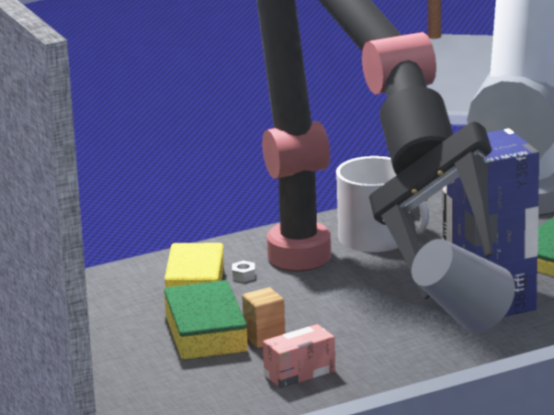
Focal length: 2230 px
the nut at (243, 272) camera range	8 ft.
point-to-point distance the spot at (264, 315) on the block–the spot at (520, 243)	1 ft.
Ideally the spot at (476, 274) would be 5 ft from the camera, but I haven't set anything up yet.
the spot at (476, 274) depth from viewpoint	7 ft.
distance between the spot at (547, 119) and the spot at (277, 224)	1 ft.
